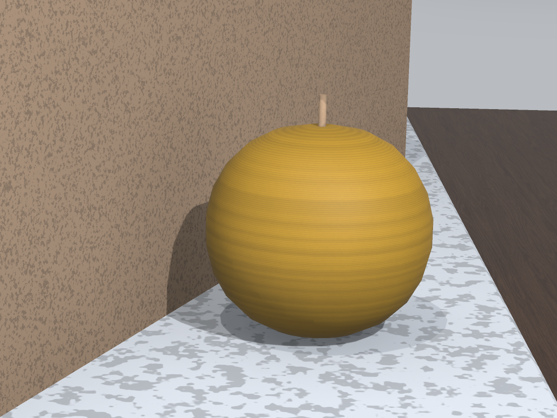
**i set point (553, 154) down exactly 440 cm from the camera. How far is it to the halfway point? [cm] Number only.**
220

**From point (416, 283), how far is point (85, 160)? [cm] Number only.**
11.4

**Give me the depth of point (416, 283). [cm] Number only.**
46.8

